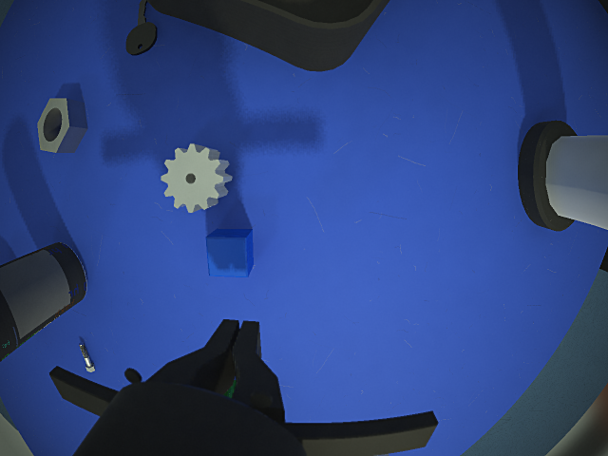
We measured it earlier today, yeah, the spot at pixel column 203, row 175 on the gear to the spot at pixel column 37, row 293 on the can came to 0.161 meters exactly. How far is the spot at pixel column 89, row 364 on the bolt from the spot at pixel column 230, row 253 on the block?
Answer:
I get 0.242 meters.
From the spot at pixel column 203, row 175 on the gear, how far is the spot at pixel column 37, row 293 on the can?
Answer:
Straight line: 0.161 meters.
